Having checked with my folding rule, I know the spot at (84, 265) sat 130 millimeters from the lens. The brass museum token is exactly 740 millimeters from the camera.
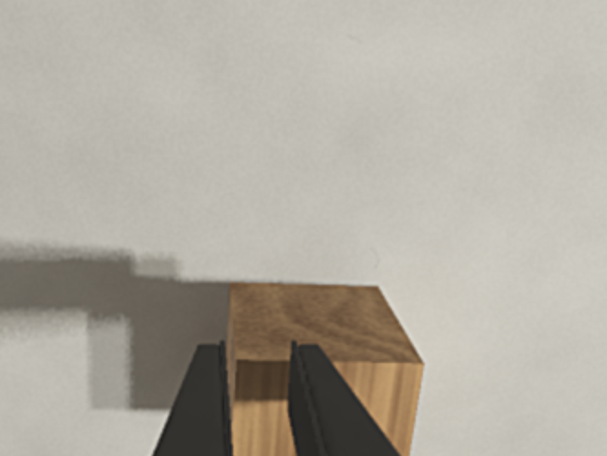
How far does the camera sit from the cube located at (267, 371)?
108 millimeters
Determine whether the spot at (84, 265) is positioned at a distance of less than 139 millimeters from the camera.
Yes
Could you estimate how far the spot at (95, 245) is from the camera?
129 millimeters
